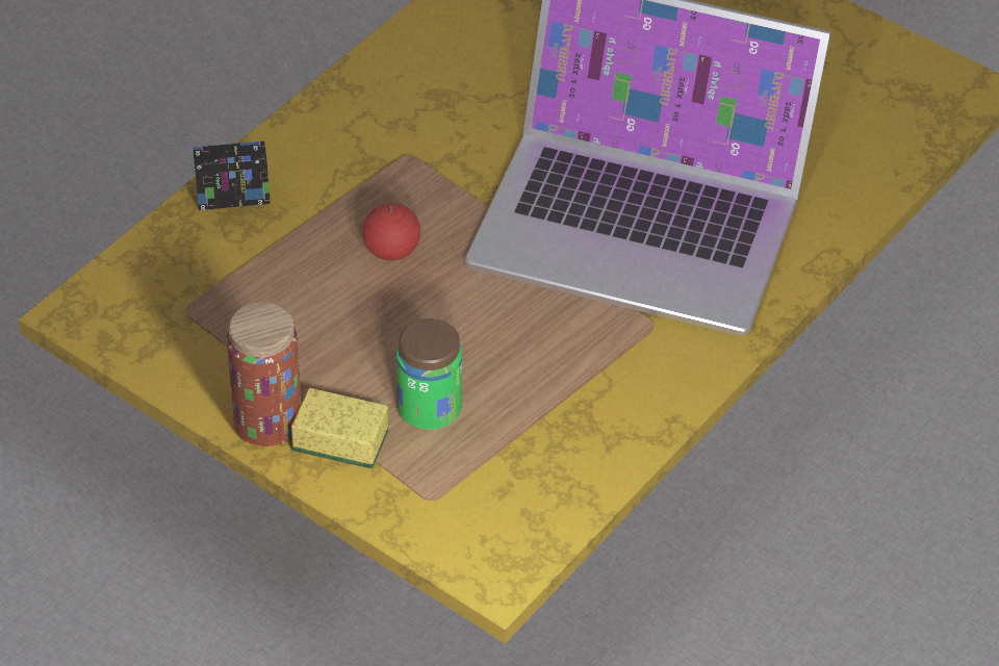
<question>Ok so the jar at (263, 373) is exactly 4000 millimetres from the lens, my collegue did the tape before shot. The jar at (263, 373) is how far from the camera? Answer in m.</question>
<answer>4m</answer>
